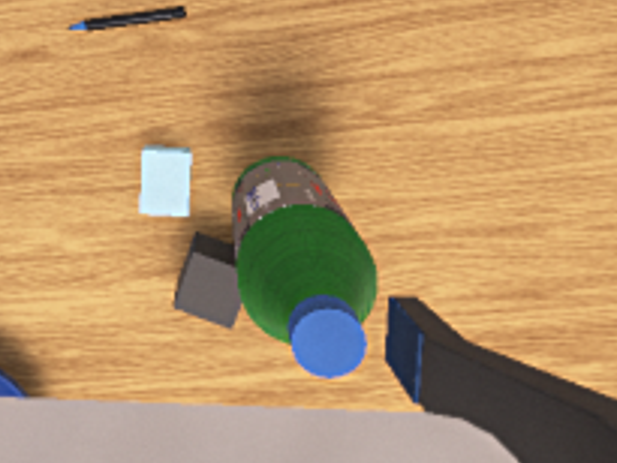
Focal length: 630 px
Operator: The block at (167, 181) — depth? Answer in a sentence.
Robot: Seen from the camera, the block at (167, 181) lies at a depth of 43.5 centimeters.
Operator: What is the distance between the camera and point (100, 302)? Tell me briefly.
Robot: Measured from the camera, point (100, 302) is 47.5 centimeters away.
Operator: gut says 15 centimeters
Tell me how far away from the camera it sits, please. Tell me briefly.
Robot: Point (100, 302) is at a depth of 47.5 centimeters.
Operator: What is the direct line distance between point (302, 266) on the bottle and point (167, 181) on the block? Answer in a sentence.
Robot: Measured point to point, point (302, 266) on the bottle and point (167, 181) on the block are 16.7 centimeters apart.
